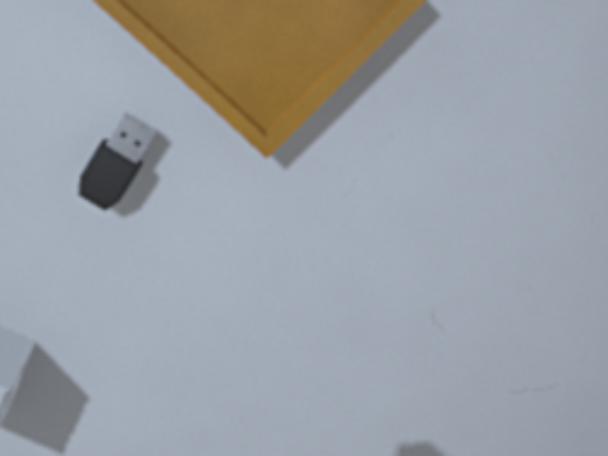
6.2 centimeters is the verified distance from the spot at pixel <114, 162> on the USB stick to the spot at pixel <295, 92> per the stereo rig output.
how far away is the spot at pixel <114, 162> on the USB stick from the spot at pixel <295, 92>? 6.2 centimeters
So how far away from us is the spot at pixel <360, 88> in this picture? roughly 24.1 centimeters
